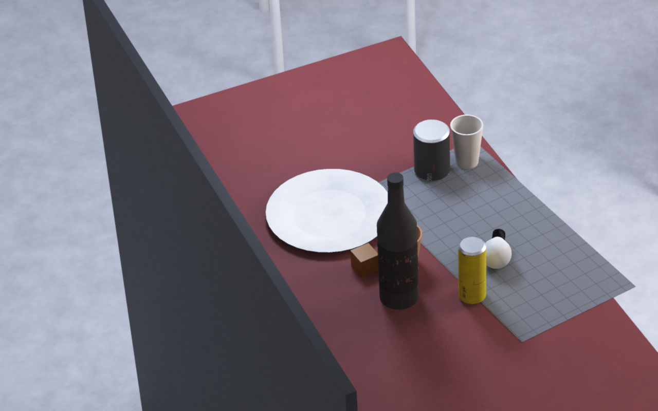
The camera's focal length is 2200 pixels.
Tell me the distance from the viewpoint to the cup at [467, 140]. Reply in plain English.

The scene depth at the cup at [467, 140] is 4.47 m.

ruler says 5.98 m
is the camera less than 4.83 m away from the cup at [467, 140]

No

